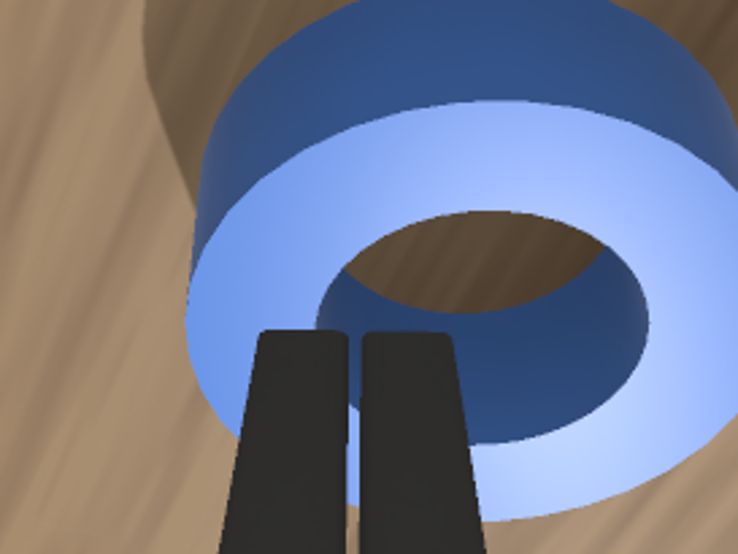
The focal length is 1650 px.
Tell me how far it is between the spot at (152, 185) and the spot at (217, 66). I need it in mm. The distance from the spot at (152, 185) to the spot at (217, 66) is 17mm.
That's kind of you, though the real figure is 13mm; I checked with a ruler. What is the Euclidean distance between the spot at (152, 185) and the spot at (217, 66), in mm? Measured point to point, the spot at (152, 185) and the spot at (217, 66) are 13mm apart.
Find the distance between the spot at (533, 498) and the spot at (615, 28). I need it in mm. A string stretched from the spot at (533, 498) to the spot at (615, 28) would measure 40mm.
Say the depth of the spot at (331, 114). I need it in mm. The spot at (331, 114) is at a depth of 110mm.
